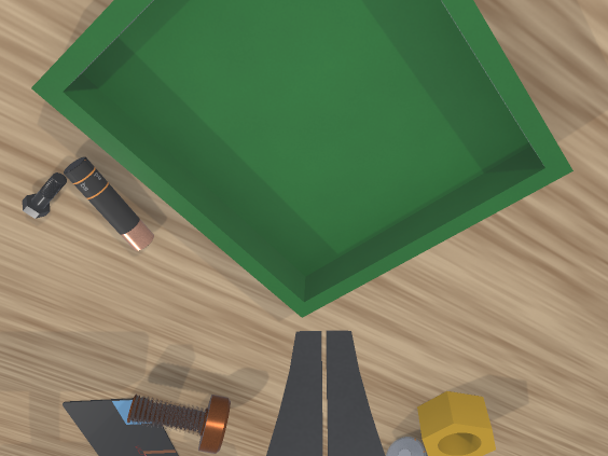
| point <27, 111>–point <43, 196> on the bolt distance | 35 mm |
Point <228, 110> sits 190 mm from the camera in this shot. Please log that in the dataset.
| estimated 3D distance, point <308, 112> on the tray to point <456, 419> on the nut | 195 mm |
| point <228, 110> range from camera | 190 mm |
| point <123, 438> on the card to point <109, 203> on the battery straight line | 201 mm |
